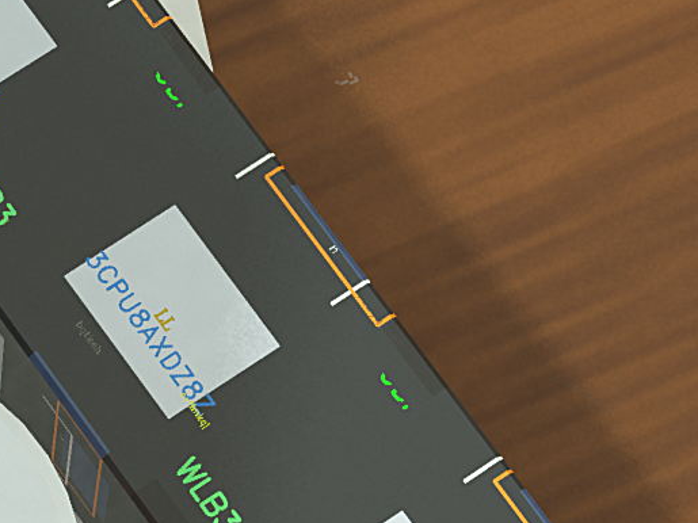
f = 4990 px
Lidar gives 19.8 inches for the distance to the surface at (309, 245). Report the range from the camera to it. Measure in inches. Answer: 19.8 inches.
